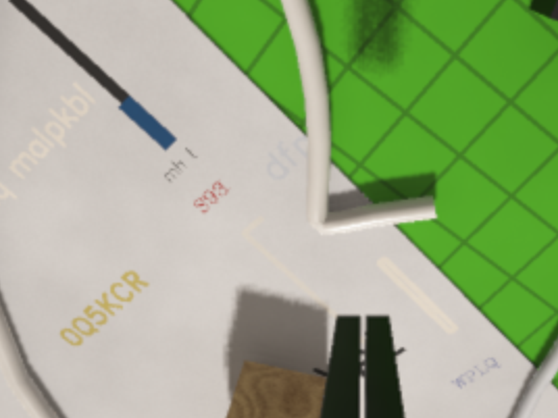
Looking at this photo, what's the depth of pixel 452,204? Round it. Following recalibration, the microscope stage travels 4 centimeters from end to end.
Measured from the camera, pixel 452,204 is 15 centimeters away.
